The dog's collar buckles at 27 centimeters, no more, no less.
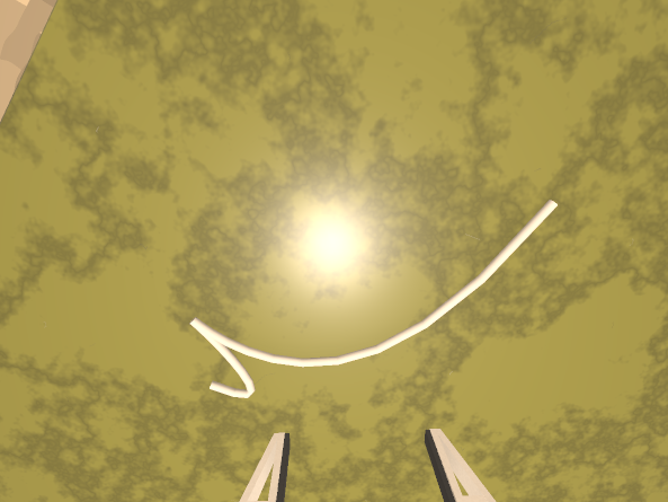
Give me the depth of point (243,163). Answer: approx. 22.3 centimeters
